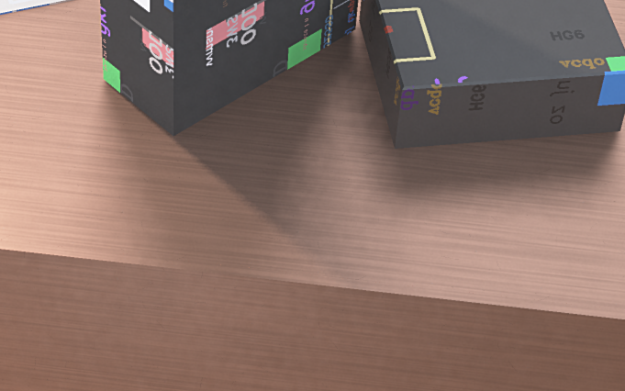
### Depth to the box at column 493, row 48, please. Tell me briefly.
About 60.6 cm.

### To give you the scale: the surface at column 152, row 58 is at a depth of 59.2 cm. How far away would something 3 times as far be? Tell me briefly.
That comes to 177.6 cm.

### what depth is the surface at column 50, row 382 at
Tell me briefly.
61.5 cm.

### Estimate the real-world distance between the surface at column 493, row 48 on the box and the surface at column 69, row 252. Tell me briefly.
It comes to 16.2 cm.

